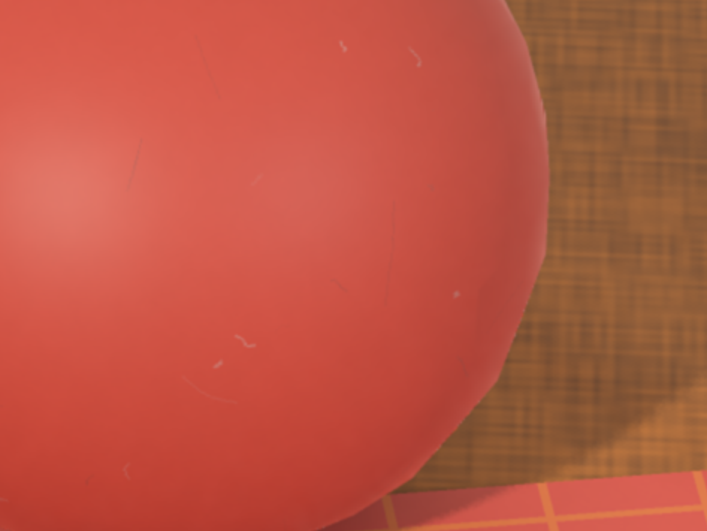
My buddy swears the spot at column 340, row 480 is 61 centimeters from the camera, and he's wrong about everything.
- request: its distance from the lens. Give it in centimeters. 76.6
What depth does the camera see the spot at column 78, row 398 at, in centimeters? 75.2
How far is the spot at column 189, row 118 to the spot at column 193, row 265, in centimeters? 1.4
